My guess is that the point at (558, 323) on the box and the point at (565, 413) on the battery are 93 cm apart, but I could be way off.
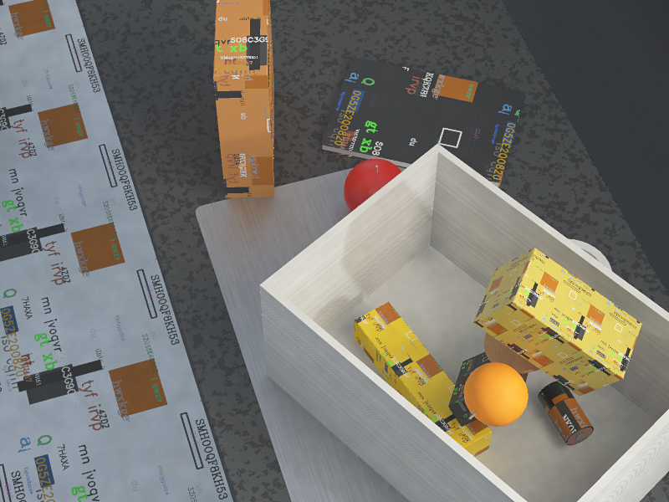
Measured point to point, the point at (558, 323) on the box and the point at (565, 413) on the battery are 18 cm apart.
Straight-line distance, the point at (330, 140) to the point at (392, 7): 25 cm.
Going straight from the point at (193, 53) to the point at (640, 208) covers 64 cm.
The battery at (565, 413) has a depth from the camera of 149 cm.
